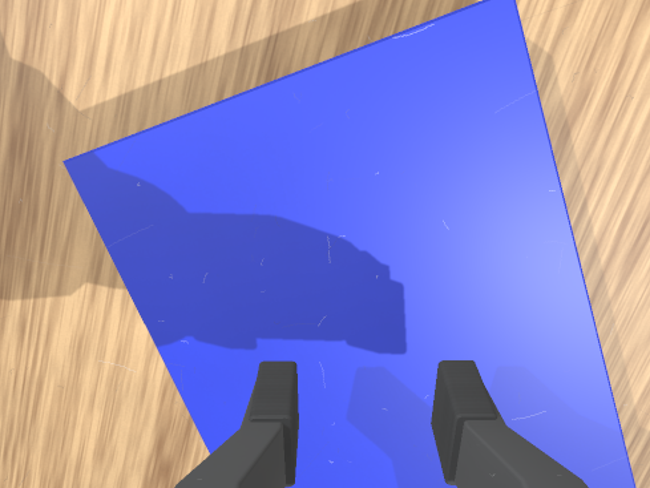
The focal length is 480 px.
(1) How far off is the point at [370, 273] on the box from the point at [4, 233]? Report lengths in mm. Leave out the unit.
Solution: 133
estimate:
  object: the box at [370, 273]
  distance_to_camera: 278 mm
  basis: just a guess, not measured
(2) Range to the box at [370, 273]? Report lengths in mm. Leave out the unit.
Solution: 145
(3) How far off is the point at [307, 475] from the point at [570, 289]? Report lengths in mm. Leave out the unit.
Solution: 106
